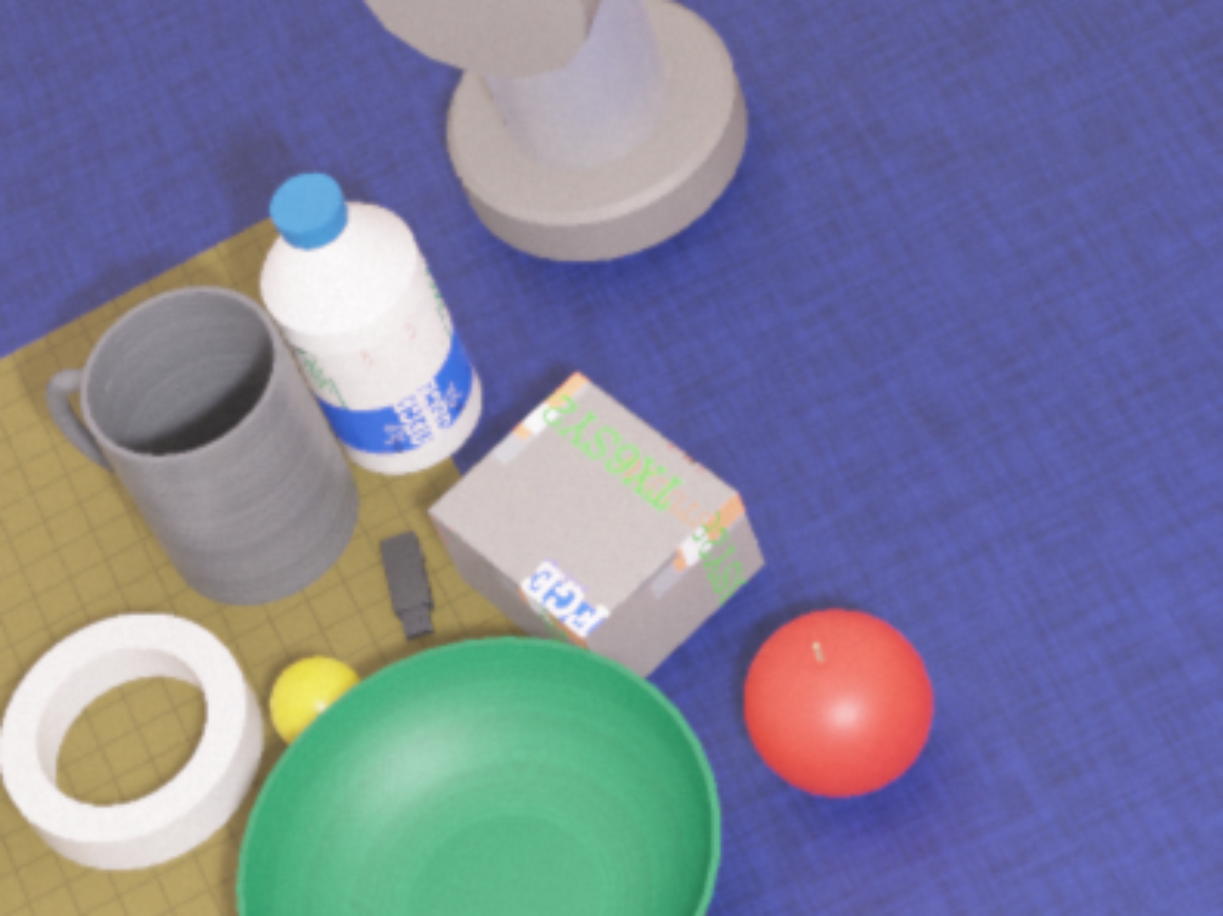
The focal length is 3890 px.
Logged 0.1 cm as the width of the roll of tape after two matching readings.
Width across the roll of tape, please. 0.1 cm can't be right. It looks like about 0.1 metres.
